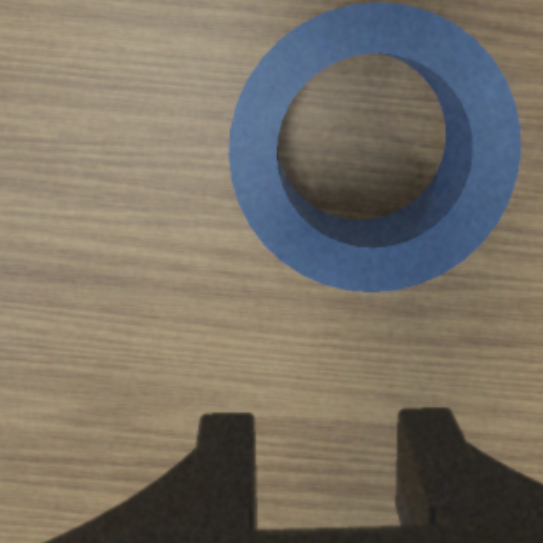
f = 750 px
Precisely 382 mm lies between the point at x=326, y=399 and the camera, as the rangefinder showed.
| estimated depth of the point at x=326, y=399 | 382 mm |
